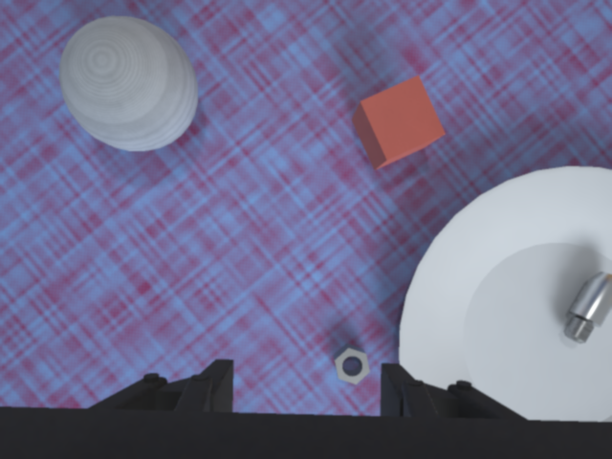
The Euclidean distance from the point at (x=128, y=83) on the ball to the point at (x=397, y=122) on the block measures 134 mm.
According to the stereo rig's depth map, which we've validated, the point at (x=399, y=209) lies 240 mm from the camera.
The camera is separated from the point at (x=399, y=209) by 240 mm.
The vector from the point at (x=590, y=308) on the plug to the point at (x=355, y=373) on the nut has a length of 140 mm.
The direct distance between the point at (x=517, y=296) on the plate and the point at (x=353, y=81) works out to 166 mm.
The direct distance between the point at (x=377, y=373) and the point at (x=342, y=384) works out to 22 mm.
